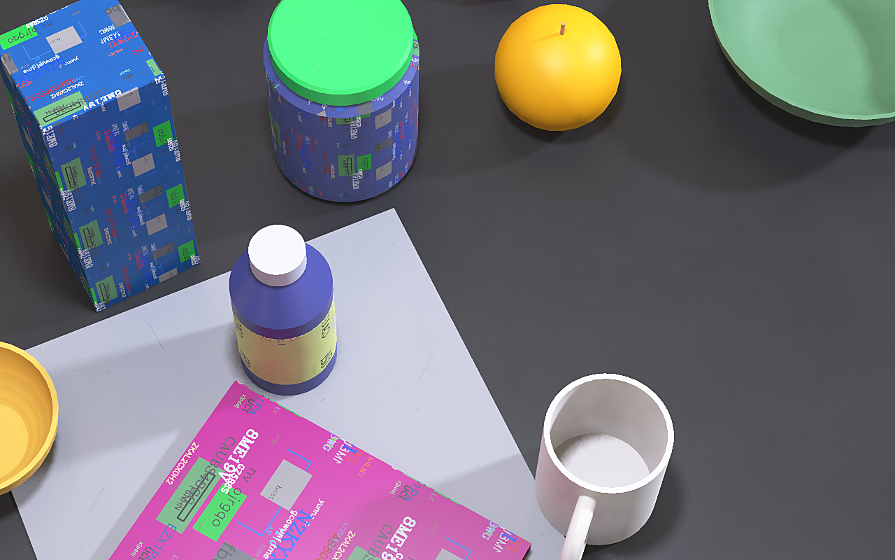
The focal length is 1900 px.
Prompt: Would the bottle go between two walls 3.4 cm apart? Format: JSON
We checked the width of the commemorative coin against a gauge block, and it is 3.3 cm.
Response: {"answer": false}

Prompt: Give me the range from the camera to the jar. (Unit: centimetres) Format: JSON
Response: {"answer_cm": 105.4}

